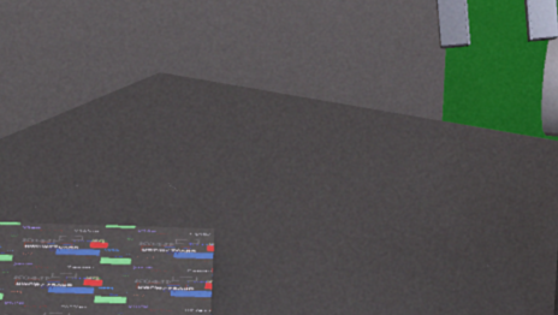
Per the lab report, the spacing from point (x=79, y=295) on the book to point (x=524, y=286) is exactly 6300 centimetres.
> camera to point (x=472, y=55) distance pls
298 centimetres
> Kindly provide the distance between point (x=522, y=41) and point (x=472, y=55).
6 centimetres
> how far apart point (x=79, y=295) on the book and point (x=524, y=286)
6300 centimetres can't be right. It looks like about 29 centimetres.
